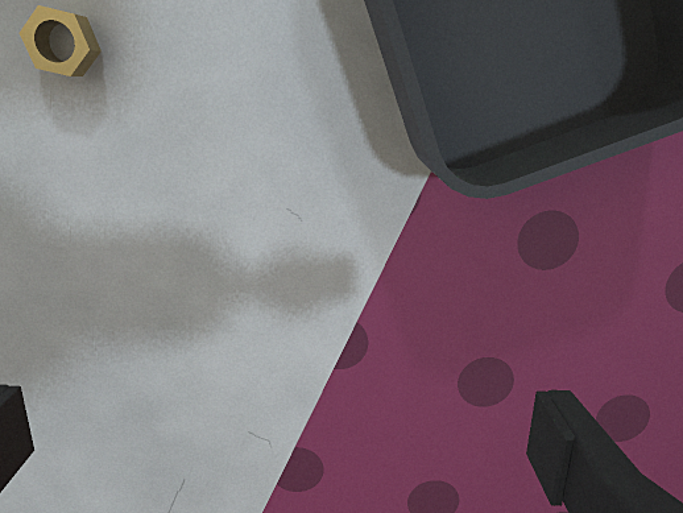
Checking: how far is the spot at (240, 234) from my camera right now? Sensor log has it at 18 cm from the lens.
18 cm
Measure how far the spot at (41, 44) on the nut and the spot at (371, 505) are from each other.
19 cm
